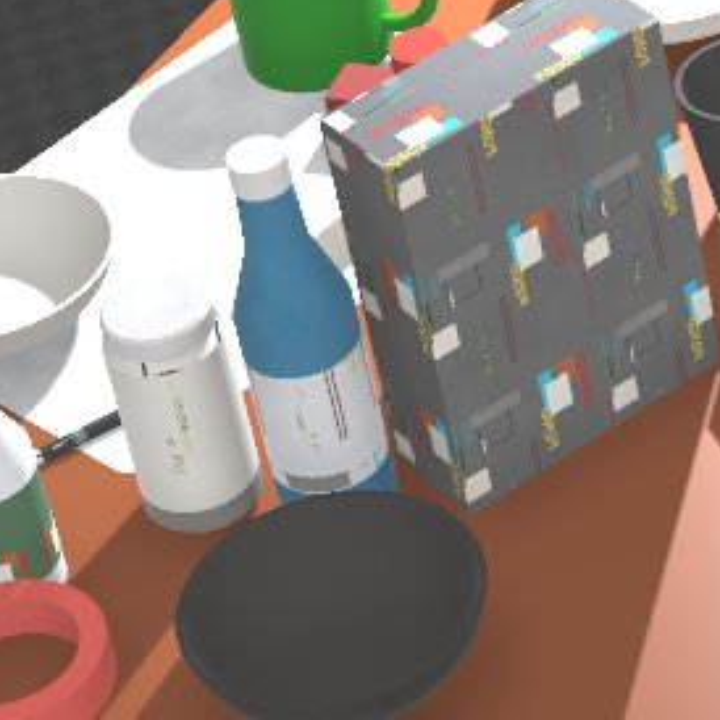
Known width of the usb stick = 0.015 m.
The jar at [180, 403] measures 0.06 m across.
